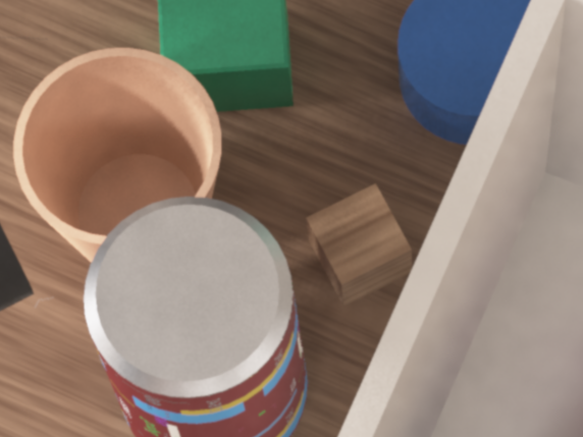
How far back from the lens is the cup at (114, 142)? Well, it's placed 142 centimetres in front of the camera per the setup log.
142 centimetres.
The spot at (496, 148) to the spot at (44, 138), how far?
26.9 centimetres.
